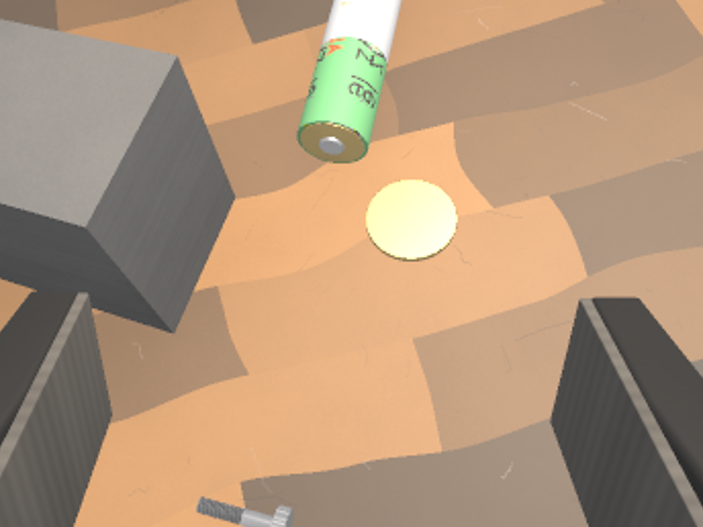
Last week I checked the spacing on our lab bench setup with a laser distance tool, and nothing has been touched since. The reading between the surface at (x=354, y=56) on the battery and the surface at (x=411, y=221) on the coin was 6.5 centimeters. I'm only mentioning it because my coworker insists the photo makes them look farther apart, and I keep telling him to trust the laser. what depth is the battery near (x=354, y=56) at 26.8 centimeters
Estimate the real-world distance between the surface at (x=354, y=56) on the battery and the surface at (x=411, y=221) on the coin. 6.5 centimeters
